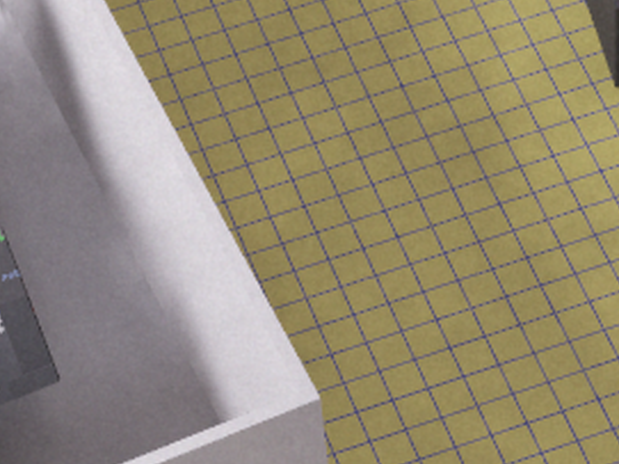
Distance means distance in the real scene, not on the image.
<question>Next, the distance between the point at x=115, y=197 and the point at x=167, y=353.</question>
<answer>roughly 0.07m</answer>
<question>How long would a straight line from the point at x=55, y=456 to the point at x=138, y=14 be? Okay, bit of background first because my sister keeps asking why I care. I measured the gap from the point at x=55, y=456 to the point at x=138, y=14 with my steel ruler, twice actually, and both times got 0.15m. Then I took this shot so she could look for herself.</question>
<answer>0.15m</answer>
